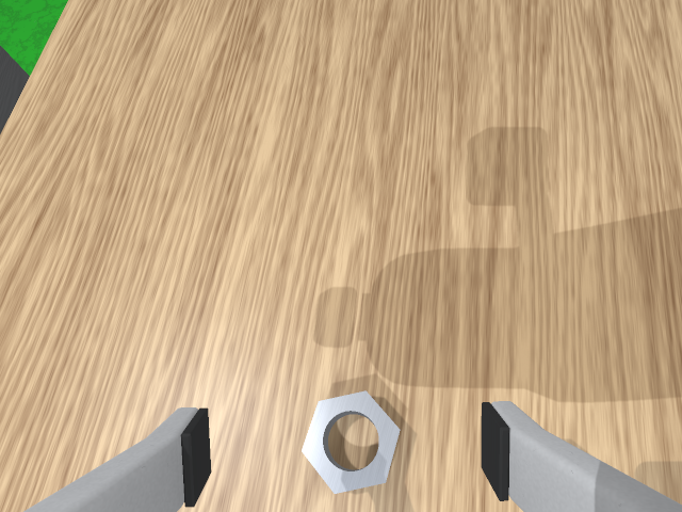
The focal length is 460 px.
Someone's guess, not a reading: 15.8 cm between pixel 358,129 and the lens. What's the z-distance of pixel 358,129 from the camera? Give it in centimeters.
29.3 cm
